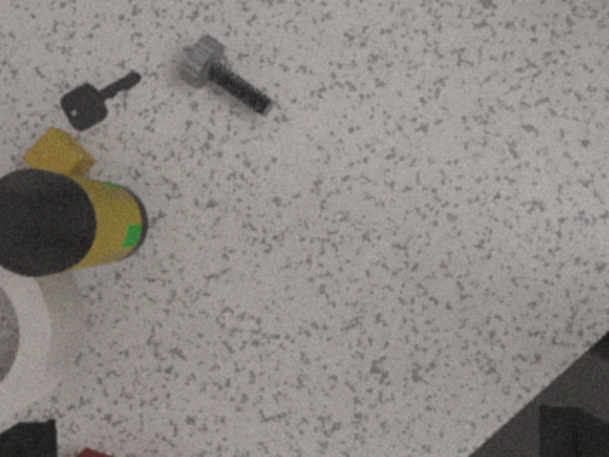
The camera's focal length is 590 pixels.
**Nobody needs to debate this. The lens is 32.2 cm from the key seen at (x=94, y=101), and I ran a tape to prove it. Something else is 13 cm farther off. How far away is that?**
45.2 cm

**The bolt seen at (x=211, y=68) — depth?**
30.6 cm

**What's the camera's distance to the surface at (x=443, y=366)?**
32.3 cm

